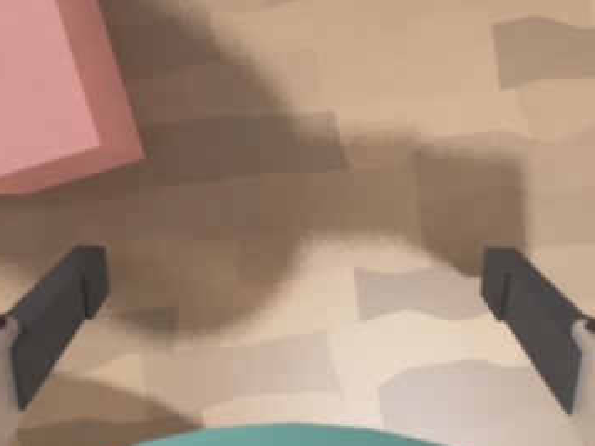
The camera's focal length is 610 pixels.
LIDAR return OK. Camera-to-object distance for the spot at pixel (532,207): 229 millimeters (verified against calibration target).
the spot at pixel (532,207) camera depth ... 229 millimeters
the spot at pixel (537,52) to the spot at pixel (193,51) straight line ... 128 millimeters
